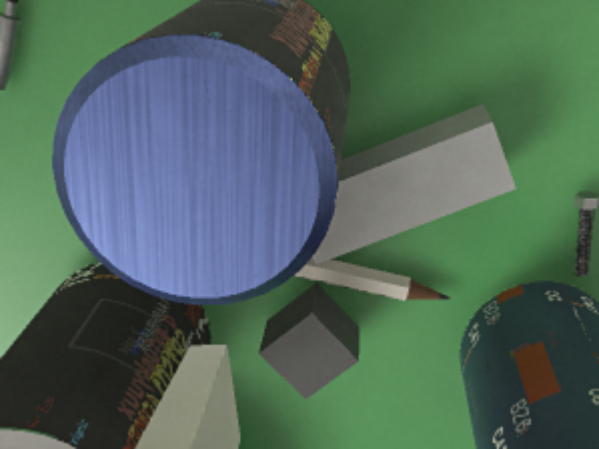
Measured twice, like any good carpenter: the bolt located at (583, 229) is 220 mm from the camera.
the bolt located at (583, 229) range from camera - 220 mm.
